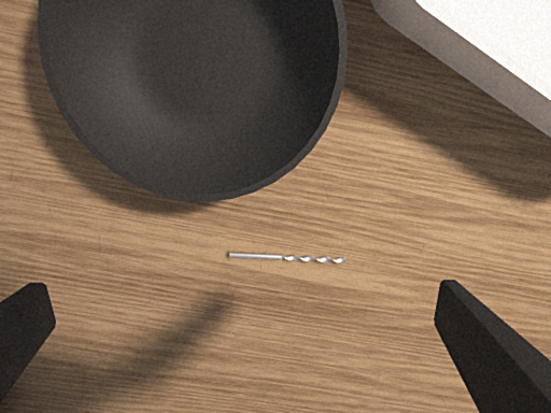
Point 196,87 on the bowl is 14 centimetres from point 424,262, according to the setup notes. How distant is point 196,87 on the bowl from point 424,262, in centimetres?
The stated value is 14 centimetres.
